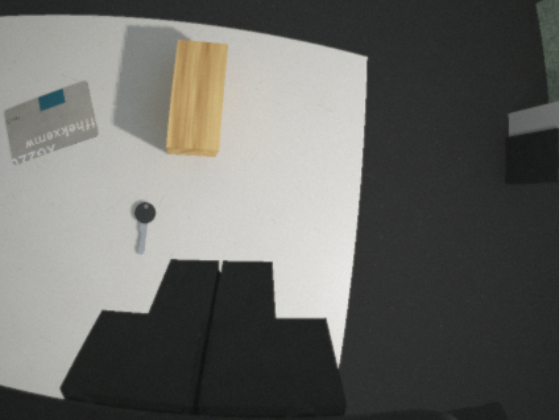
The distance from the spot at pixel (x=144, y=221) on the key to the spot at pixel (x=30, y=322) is 147 mm.
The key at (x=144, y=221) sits 304 mm from the camera.
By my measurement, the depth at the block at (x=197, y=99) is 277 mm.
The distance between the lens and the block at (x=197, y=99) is 277 mm.
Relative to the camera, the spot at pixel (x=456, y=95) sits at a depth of 1356 mm.
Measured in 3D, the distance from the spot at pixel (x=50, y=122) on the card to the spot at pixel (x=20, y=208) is 81 mm.
